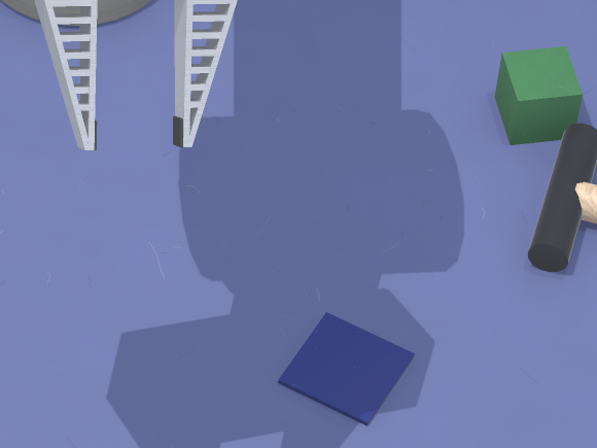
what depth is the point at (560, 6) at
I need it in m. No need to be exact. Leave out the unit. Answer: 2.2
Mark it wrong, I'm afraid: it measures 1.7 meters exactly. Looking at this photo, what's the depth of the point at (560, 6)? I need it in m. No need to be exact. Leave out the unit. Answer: 1.7
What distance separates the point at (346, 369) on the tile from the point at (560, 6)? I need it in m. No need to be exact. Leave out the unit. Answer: 0.3
